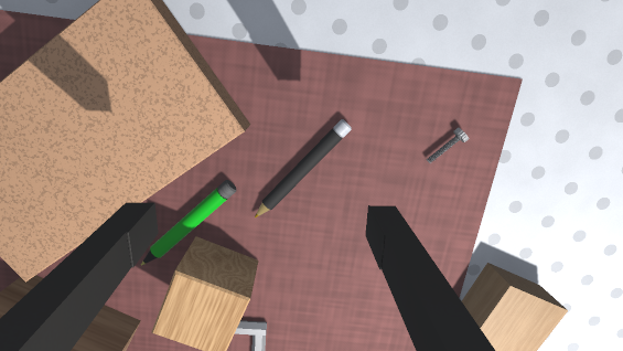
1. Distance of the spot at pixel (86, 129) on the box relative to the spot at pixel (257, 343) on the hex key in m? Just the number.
0.183
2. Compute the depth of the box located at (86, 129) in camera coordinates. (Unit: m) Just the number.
0.197
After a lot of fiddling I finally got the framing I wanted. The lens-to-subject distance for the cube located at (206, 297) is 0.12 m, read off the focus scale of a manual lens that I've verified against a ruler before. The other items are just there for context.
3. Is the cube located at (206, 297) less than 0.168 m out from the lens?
yes
